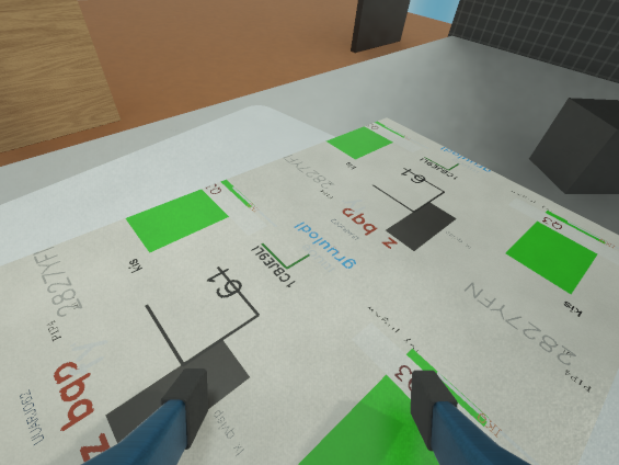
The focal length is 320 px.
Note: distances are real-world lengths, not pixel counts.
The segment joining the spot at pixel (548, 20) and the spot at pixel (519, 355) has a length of 52 cm.
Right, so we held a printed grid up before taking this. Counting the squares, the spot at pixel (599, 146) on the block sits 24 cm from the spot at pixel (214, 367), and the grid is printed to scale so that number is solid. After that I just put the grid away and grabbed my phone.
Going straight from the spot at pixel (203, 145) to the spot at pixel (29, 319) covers 14 cm.
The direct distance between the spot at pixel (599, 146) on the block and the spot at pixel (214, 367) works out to 24 cm.
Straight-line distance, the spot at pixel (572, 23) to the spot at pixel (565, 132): 31 cm.
